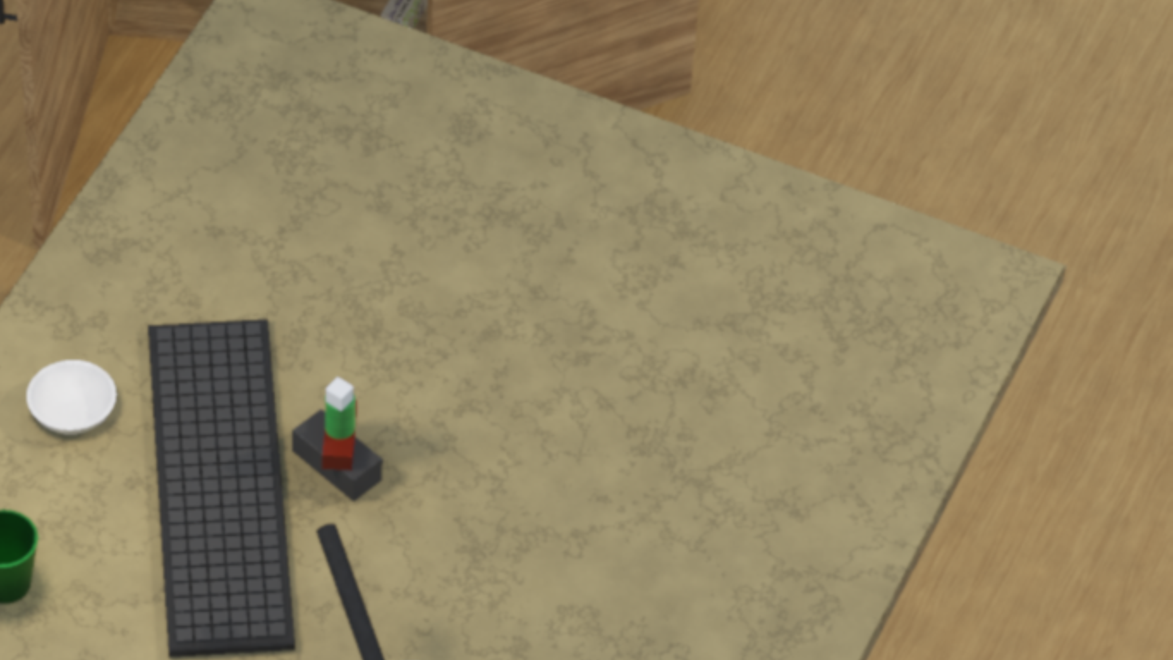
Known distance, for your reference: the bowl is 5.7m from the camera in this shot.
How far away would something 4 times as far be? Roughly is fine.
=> 22.8m
